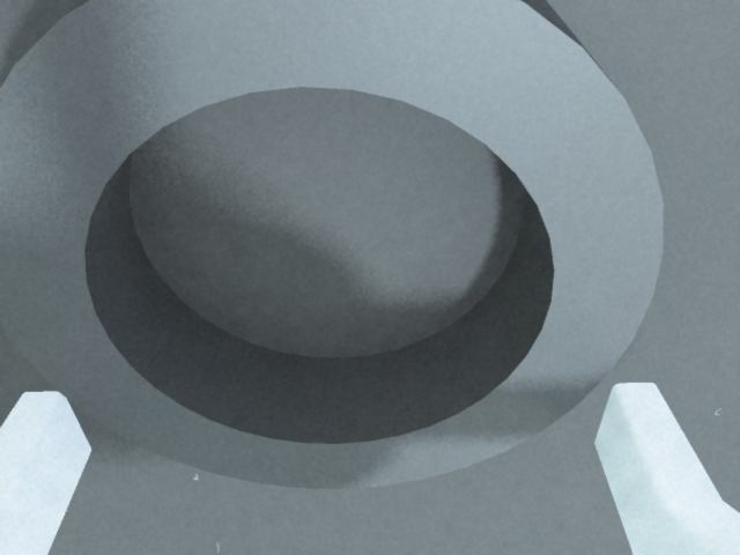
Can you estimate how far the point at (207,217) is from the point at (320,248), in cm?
about 2.3cm

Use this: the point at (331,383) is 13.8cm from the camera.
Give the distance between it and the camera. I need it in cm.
13.8cm

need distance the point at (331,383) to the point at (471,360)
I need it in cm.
about 3.2cm

